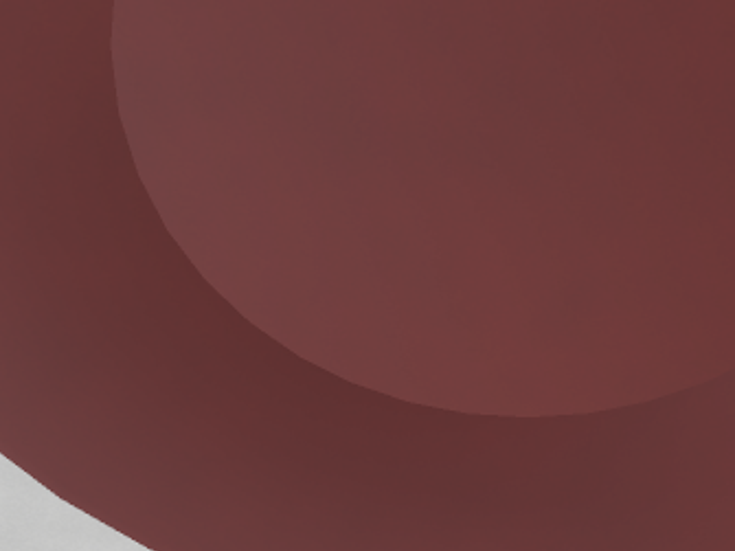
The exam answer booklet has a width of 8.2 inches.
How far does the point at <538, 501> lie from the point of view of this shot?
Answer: The range from the camera to the point at <538, 501> is 9 inches.
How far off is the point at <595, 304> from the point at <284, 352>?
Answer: In the real scene, the point at <284, 352> and the point at <595, 304> are separated by 2.2 inches, point to point.
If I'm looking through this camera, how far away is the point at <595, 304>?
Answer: The point at <595, 304> has a depth from the camera of 8.1 inches.
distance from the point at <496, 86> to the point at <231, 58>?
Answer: Between the point at <496, 86> and the point at <231, 58>, the distance is 1.6 inches.
